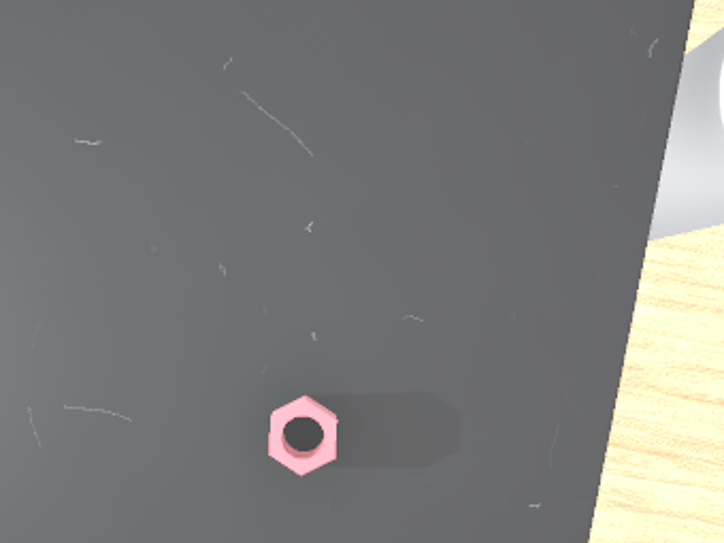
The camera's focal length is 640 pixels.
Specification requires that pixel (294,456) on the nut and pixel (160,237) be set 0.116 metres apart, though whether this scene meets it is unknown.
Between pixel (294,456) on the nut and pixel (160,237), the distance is 0.103 metres.
